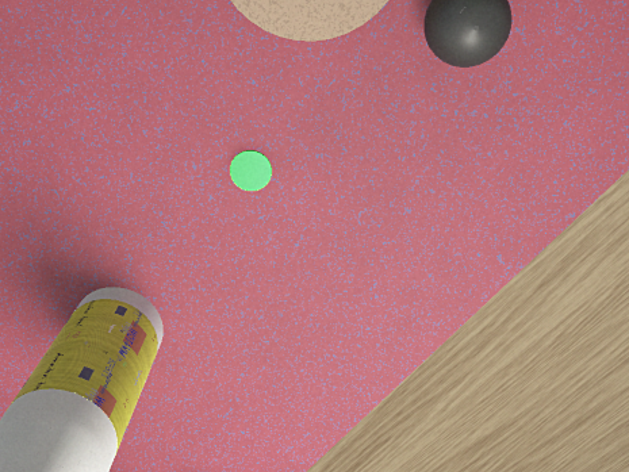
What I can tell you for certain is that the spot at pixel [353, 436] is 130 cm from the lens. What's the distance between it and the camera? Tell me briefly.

130 cm.

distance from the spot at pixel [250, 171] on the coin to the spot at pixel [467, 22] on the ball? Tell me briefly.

I get 13.6 cm.

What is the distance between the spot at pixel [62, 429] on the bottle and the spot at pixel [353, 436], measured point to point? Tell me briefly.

I get 107.6 cm.

